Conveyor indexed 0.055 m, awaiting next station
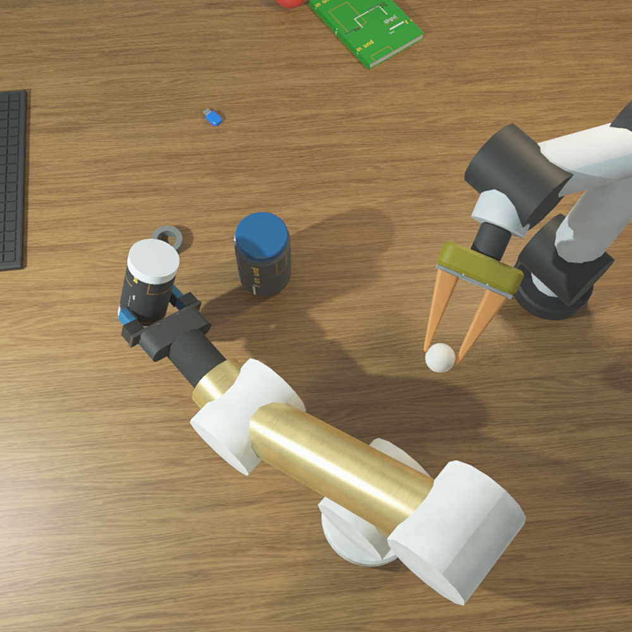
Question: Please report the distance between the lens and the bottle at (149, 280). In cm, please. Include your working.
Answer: True span ≈ 11.8 cm
Endpoints: (138, 320), (158, 240)
Span in the image = √((158 − 138)² + (320 − 240)²) = 82 px
Focal length ≈ 820 px
Depth = focal length × true span / span in the image = 820 × 11.8 / 82 = 118.0 cm
